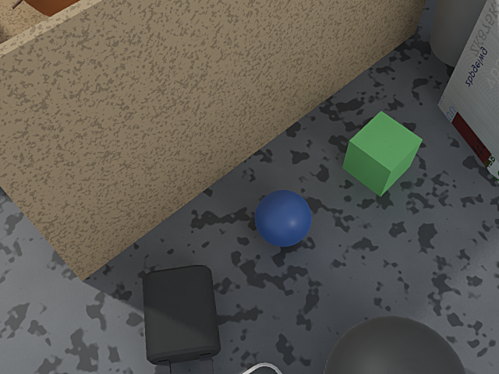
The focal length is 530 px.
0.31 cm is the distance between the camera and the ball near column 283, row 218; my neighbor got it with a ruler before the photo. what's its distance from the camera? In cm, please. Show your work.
0.31 cm can't be right, so I'll go by the picture.
True size ≈ 3.2 cm
Edge pixels: (255, 218), (311, 218)
Size in the image = 311 - 255 = 56 px
Distance = focal length * true size / size in the image = 530 * 3.2 / 56 = 30.3 cm
